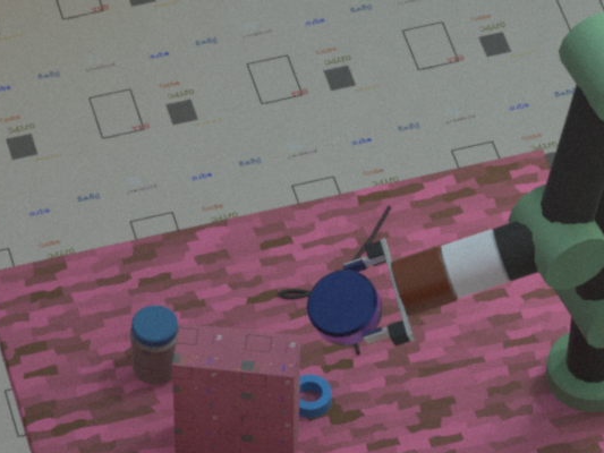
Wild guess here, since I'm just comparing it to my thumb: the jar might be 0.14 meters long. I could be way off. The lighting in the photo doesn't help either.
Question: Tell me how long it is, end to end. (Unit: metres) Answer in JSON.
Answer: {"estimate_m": 0.1}

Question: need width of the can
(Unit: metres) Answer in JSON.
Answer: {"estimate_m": 0.09}

